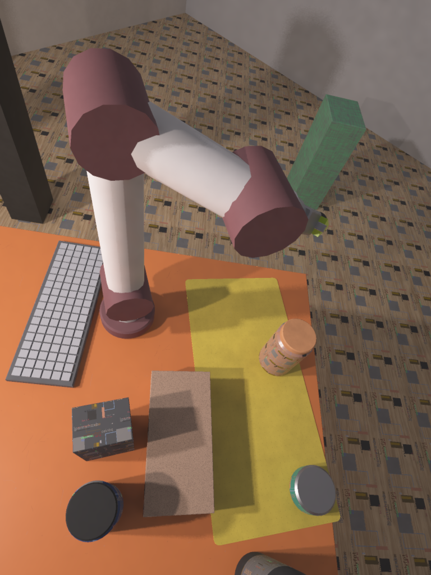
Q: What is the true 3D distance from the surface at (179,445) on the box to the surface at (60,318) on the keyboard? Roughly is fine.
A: 38cm.
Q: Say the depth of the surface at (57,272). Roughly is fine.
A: 81cm.
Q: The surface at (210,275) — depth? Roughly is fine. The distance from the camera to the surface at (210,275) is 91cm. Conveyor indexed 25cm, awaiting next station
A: 91cm.
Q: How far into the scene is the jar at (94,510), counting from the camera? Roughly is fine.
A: 48cm.
